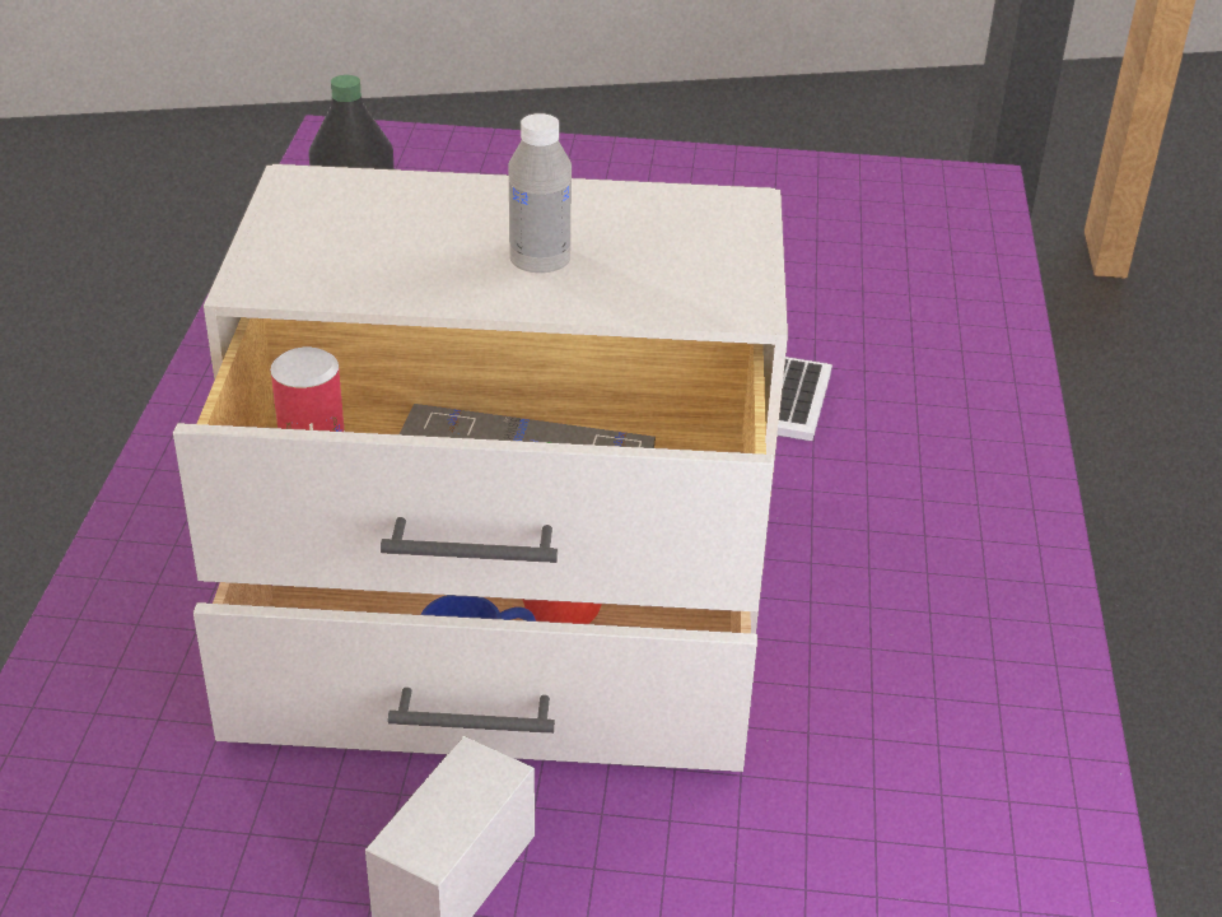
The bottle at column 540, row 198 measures 0.05 metres across.
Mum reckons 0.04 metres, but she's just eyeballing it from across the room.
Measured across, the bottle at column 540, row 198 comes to 0.05 metres.
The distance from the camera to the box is 1.25 metres.
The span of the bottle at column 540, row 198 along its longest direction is 0.13 metres.
